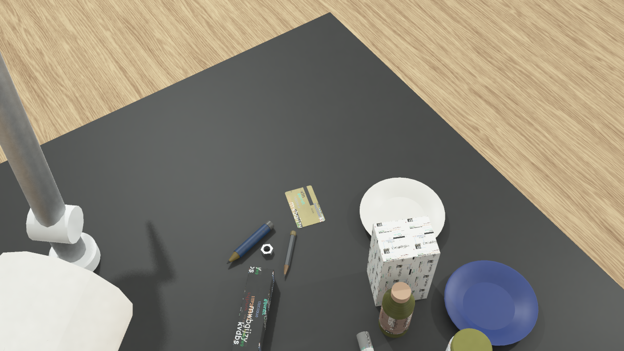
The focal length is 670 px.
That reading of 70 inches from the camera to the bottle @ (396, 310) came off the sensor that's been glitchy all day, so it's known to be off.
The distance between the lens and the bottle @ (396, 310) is 41 inches.
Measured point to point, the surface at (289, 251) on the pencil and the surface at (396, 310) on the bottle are 10 inches apart.
